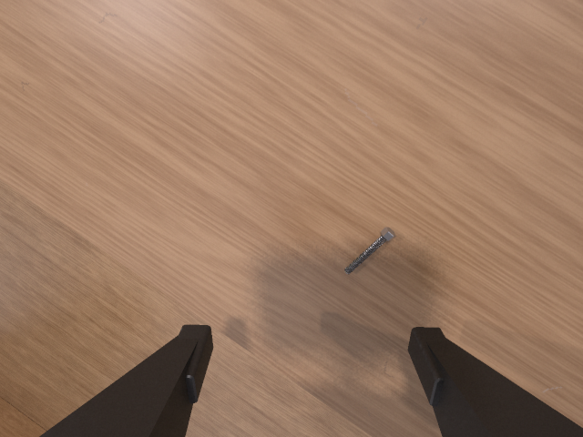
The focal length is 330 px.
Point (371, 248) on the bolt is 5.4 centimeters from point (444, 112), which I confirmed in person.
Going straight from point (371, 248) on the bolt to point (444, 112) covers 5.4 centimeters.
